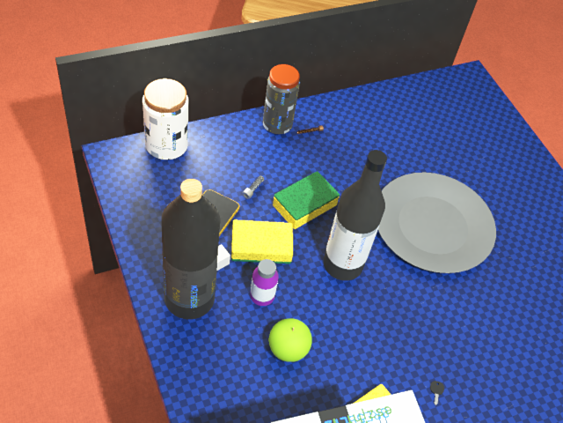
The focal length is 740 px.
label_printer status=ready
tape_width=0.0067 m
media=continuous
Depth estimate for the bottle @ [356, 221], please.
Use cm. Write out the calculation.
True size: about 7.4 cm
Endpoints: (337, 207), (380, 222)
Apparent size = sqrt((380 - 337)^2 + (222 - 207)^2) = 46 px
Distance = focal length * true size / apparent size = 740 * 7.4 / 46 = 119.0 cm
